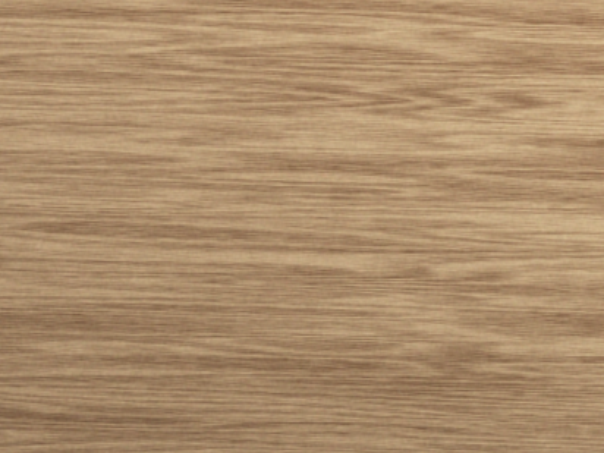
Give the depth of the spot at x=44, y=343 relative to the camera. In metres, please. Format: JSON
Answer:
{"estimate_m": 1.3}
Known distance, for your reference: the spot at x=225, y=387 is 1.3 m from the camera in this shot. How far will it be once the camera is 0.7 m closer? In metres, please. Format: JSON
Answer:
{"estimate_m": 0.6}
